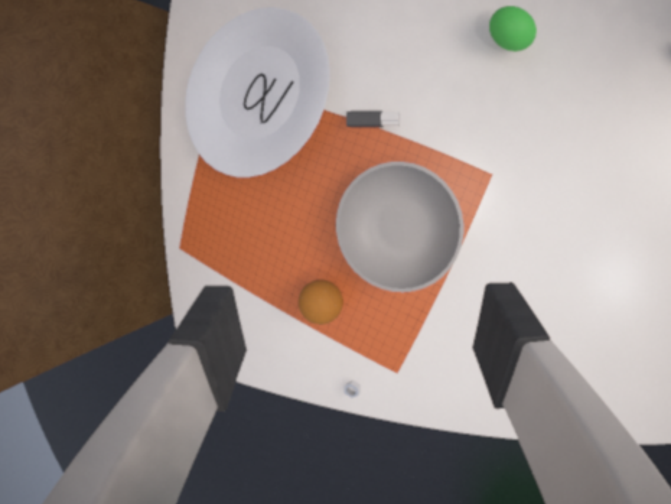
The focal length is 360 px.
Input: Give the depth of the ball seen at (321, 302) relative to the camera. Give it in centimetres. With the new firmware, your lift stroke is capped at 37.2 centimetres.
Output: 31.7 centimetres
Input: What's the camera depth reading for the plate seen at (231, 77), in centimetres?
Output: 35.2 centimetres
